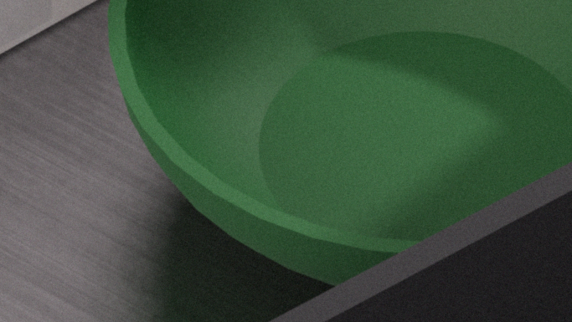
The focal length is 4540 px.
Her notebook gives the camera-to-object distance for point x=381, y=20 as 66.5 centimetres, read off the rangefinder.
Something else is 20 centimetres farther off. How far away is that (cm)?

86.5 centimetres

